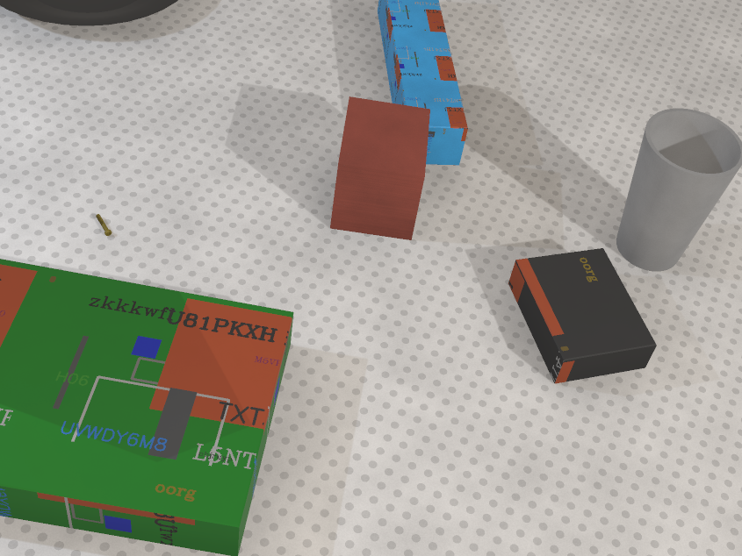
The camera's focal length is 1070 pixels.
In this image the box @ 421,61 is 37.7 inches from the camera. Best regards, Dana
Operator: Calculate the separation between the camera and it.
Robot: 37.7 inches.
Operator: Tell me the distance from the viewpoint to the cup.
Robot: 31.8 inches.
